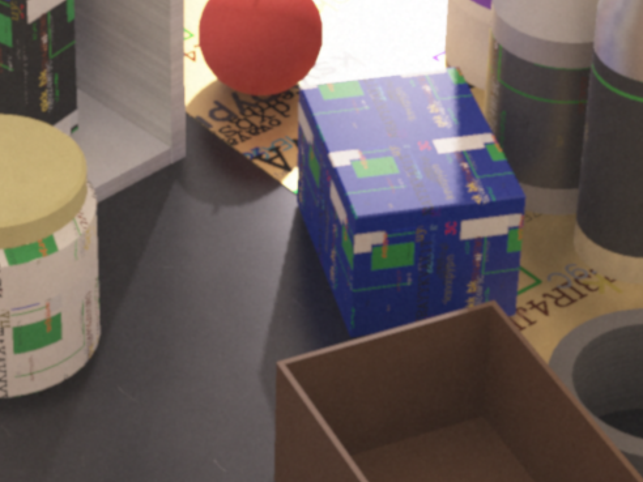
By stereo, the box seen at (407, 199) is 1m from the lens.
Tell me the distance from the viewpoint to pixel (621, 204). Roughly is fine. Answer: 1.04m
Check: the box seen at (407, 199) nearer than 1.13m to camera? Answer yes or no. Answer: yes
